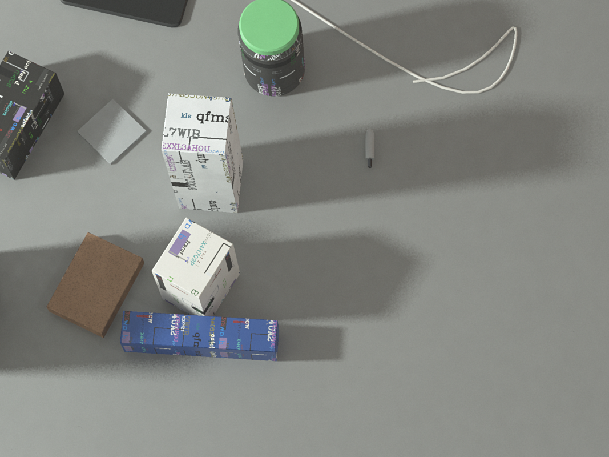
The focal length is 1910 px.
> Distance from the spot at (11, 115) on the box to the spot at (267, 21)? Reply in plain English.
Straight-line distance, the spot at (11, 115) on the box to the spot at (267, 21): 0.33 m.
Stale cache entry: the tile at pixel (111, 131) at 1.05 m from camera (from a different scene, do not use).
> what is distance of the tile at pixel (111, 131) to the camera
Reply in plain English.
The distance between the lens and the tile at pixel (111, 131) is 2.37 m.
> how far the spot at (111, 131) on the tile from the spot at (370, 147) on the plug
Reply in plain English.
A string stretched from the spot at (111, 131) on the tile to the spot at (370, 147) on the plug would measure 0.32 m.
